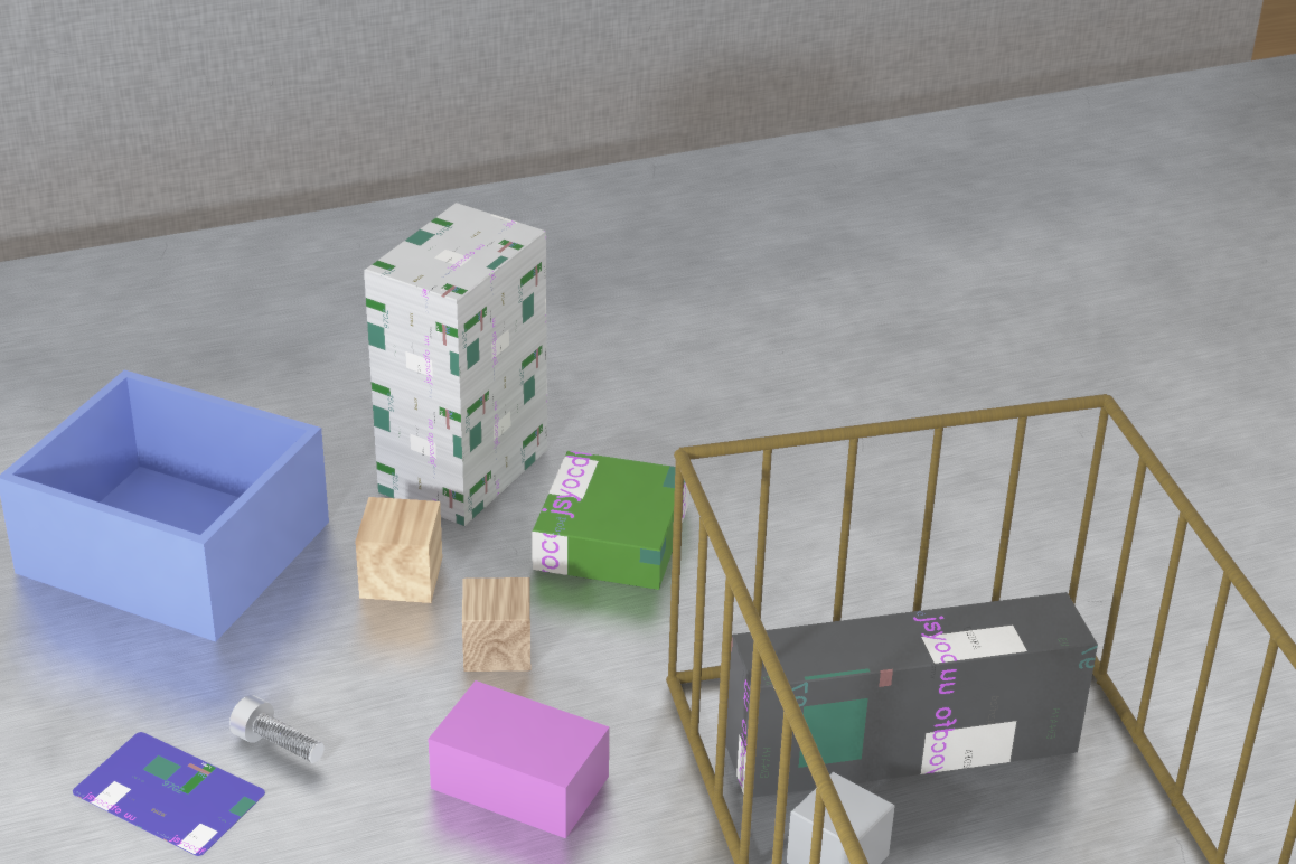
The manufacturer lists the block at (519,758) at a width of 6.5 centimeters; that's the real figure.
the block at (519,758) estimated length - 9.6 centimeters
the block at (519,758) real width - 6.5 centimeters
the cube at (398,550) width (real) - 5.3 centimeters
